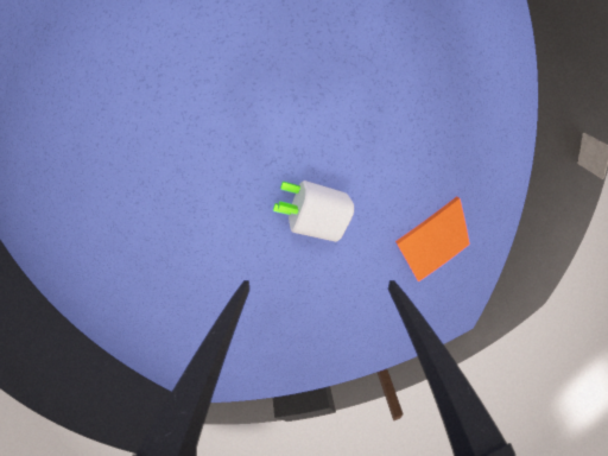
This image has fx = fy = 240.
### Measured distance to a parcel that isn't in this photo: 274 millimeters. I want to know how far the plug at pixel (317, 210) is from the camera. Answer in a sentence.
The depth is 186 millimeters.

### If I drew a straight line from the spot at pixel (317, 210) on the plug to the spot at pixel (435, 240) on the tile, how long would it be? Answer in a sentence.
I get 180 millimeters.

